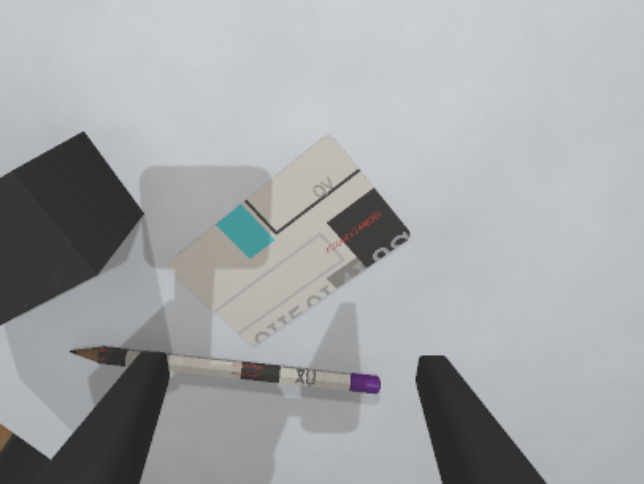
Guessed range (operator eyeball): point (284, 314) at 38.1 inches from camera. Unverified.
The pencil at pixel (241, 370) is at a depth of 8.1 inches.
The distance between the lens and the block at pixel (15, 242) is 5.1 inches.
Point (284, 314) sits 7.9 inches from the camera.
